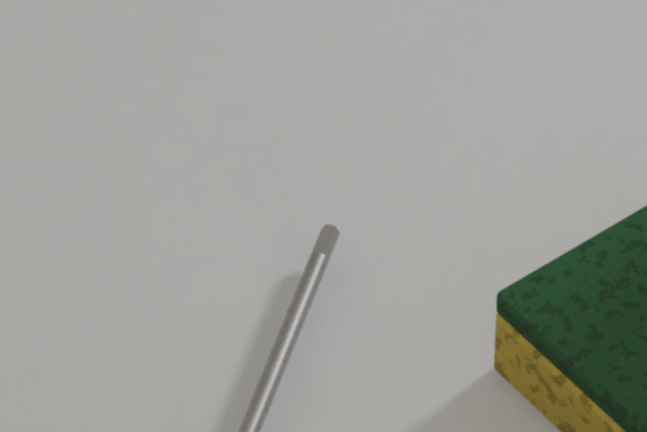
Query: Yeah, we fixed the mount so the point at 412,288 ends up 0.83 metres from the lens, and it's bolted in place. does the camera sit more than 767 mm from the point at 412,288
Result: Yes
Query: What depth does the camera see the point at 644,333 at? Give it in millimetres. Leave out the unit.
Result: 783
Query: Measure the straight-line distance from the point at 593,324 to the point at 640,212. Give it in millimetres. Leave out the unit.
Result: 38
